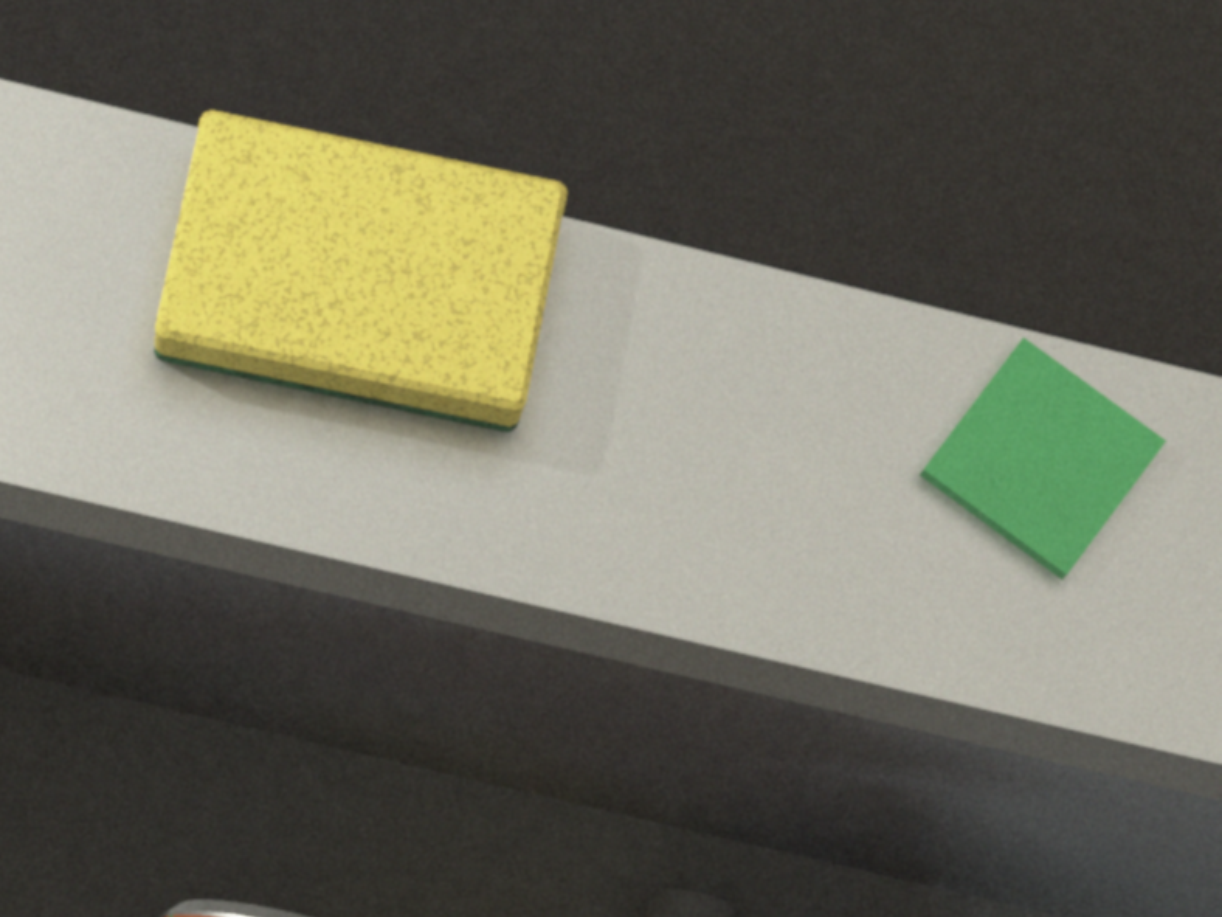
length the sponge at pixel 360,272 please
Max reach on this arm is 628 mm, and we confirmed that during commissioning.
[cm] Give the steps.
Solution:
Depth ≈ 119.5 cm
Opposite edges: (175, 233), (543, 309)
Size in the image = √((543 - 175)² + (309 - 233)²) = 376 px
Focal length ≈ 4240 px
Real size = depth × size in the image / focal length = 119.5 × 376 / 4240 = 10.6 cm
